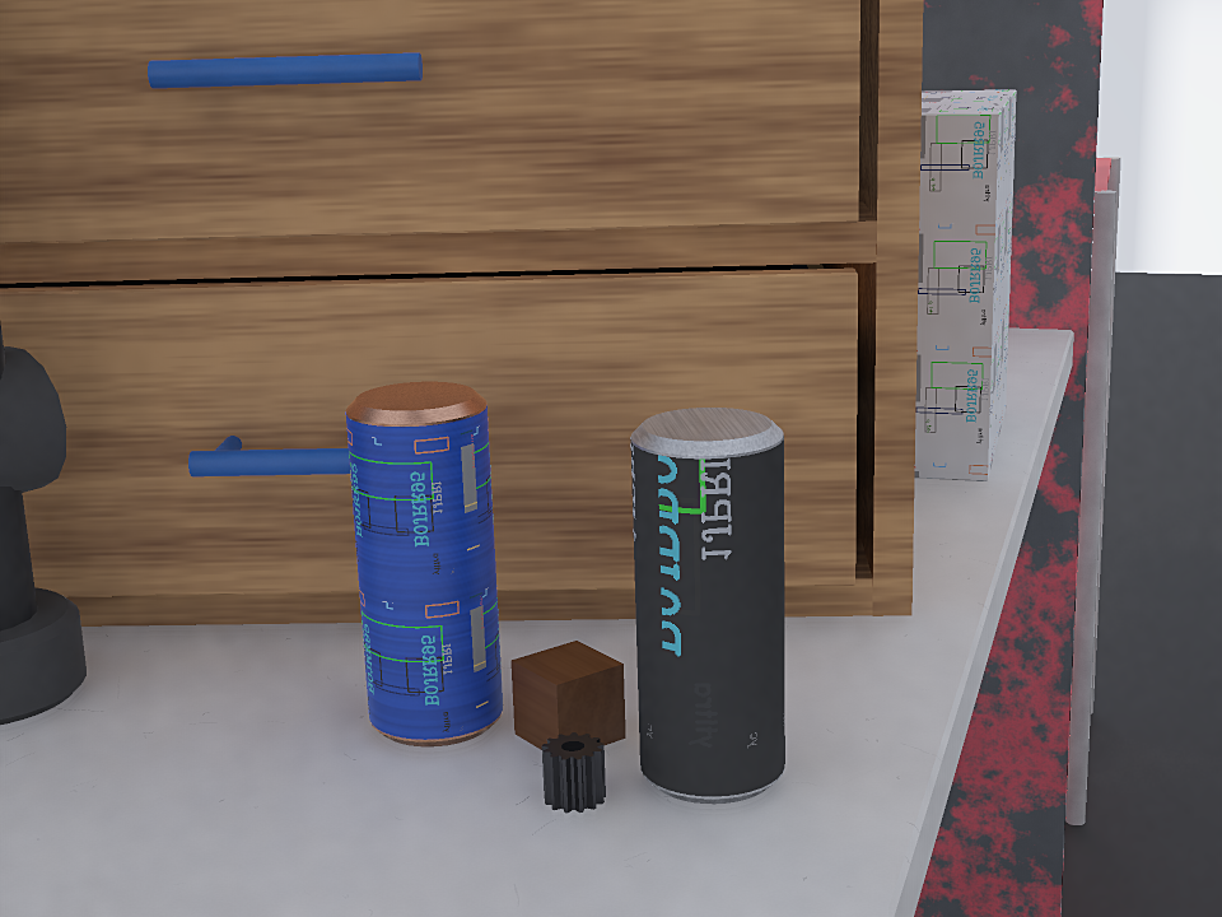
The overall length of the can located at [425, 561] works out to 13.9 cm.
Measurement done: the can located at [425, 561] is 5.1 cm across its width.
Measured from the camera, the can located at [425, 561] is 63.5 cm away.
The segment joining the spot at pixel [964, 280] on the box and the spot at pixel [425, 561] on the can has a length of 42.1 cm.
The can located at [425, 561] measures 5.1 cm across.
